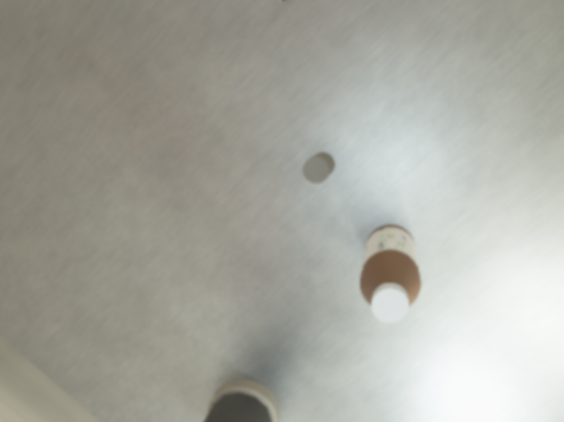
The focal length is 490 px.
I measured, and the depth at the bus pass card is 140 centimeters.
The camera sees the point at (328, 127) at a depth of 52.8 centimeters.
